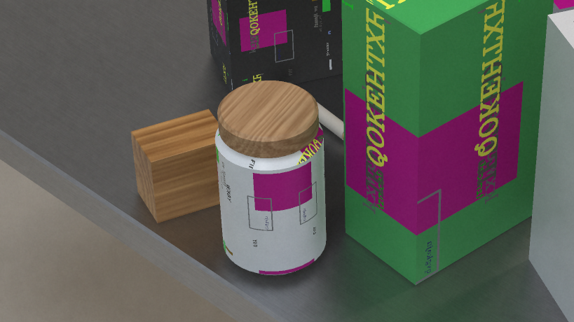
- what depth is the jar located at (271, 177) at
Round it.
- 95 cm
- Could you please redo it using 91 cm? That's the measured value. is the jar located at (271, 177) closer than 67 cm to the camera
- no
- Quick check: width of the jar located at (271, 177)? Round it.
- 6 cm
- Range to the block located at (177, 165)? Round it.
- 98 cm
